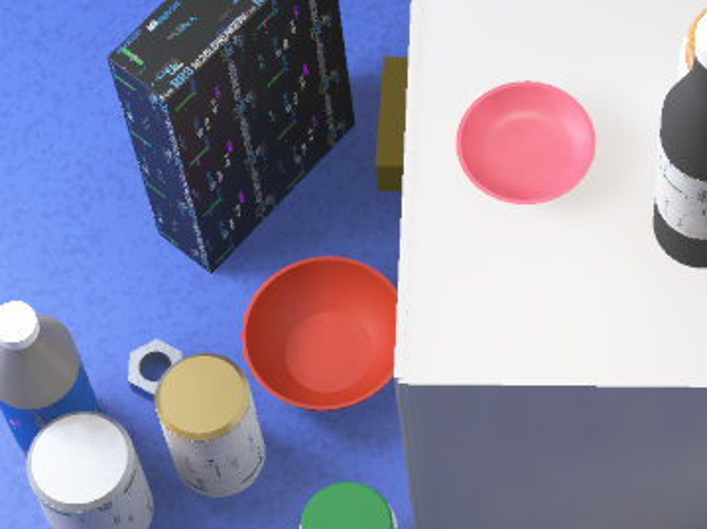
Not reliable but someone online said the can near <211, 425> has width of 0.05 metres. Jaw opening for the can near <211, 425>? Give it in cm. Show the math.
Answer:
Distance ≈ 186.6 cm
Opposite edges: (166, 440), (254, 410)
Apparent span = √((254 − 166)² + (440 − 410)²) = 93 px
Focal length ≈ 2680 px
Actual span = distance × apparent span ÷ focal length = 186.6 × 93 ÷ 2680 = 6.5 cm
